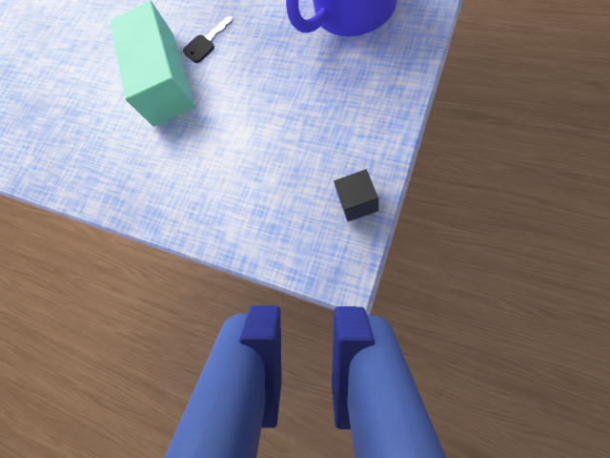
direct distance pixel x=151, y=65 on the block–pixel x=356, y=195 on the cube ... 8.3 in
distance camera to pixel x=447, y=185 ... 46.1 in
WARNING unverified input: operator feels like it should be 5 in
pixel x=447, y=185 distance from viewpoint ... 46.1 in
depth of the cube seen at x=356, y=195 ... 9.4 in
